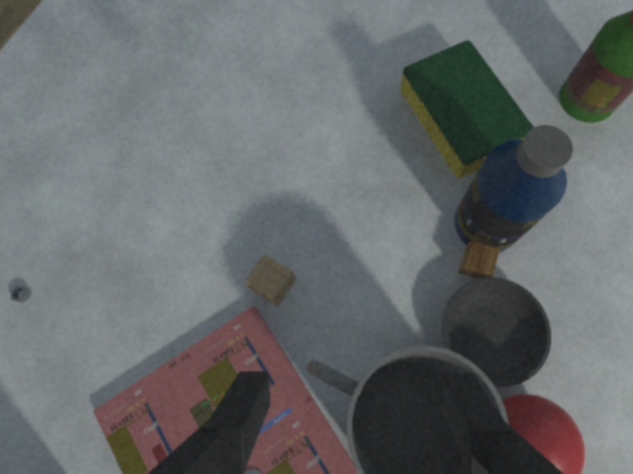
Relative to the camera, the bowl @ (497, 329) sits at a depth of 14.5 inches.
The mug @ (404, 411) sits 13.9 inches from the camera.
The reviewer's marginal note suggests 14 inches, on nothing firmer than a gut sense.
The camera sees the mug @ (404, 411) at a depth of 13.9 inches.
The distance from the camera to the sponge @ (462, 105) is 15.9 inches.
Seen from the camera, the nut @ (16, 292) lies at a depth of 16.1 inches.
